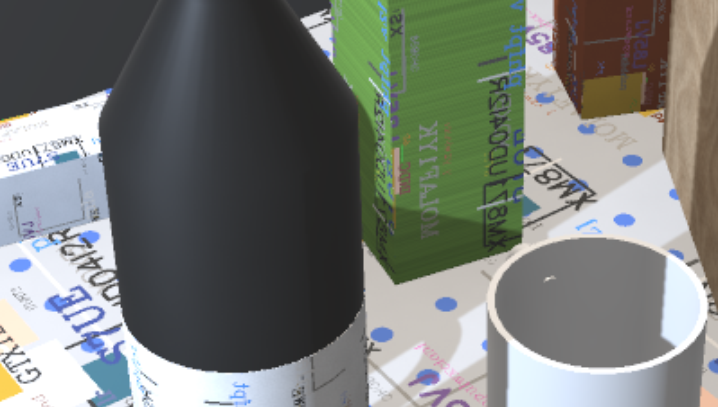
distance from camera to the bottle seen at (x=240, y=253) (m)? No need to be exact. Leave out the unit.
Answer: 0.66
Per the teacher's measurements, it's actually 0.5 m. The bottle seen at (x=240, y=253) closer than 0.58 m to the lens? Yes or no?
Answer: yes
